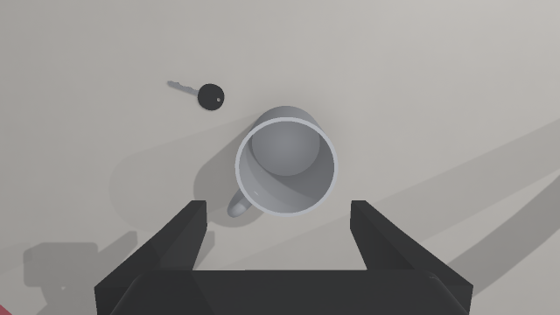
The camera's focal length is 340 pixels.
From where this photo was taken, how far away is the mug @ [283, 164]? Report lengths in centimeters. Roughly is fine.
37
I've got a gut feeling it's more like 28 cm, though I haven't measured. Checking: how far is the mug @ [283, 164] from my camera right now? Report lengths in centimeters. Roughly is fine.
37
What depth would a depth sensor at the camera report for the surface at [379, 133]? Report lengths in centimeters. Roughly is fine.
37
